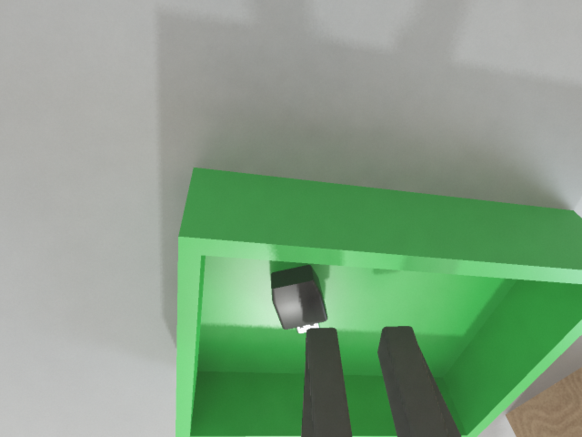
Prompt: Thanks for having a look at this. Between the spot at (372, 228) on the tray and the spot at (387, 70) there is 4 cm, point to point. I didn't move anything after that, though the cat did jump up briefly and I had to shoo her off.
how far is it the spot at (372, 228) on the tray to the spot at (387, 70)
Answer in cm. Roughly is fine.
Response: 4

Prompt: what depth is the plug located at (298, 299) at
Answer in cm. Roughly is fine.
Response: 13

